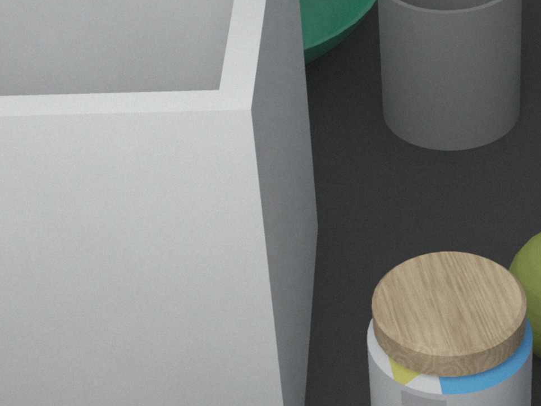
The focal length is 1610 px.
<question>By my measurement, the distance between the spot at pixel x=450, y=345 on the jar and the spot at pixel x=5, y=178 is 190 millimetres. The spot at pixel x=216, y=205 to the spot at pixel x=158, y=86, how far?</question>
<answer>roughly 223 millimetres</answer>
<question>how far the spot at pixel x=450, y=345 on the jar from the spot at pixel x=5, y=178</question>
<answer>190 millimetres</answer>
